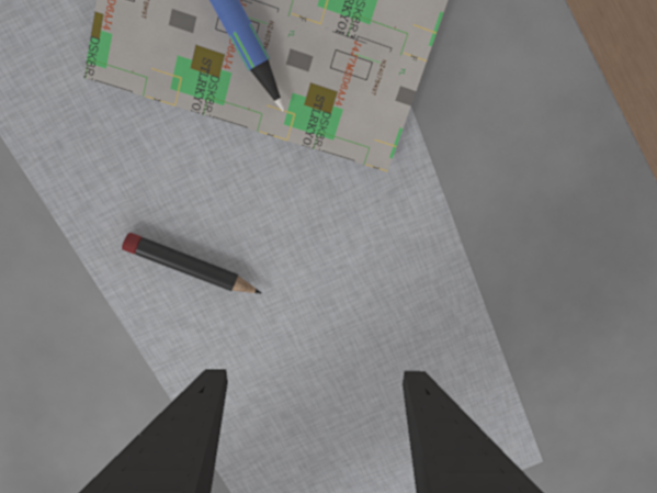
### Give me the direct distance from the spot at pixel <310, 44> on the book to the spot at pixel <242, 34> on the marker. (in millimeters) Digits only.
40

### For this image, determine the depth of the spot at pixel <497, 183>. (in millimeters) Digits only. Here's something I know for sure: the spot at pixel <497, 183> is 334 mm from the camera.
334

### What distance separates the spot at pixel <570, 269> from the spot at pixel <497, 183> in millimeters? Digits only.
86

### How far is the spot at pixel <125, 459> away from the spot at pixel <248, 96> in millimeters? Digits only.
242

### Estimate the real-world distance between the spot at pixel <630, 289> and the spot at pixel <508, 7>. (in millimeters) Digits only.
216

